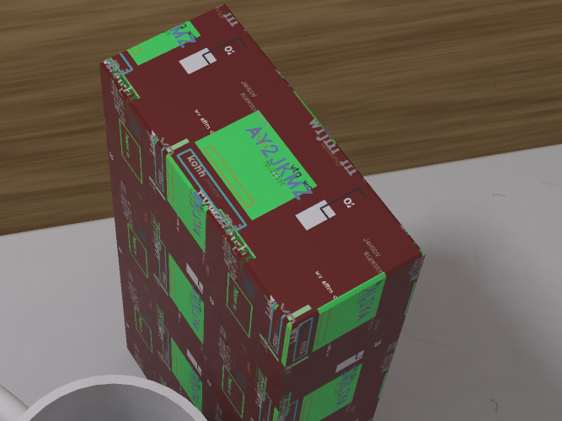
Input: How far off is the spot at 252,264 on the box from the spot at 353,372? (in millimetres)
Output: Looks like 60 mm.
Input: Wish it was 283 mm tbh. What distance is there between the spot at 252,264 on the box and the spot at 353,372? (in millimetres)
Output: Approximately 60 mm.
